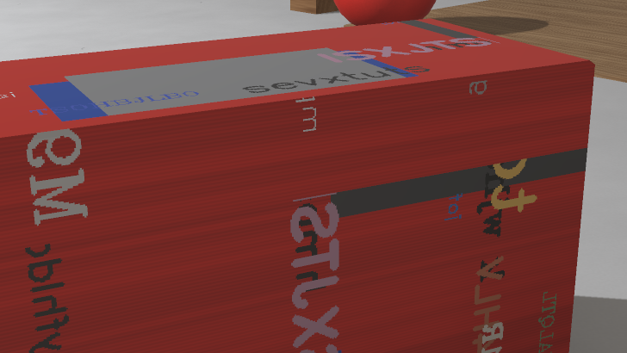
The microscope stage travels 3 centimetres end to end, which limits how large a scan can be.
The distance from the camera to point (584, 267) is 28 centimetres.
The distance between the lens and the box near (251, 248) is 17 centimetres.
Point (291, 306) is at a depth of 18 centimetres.
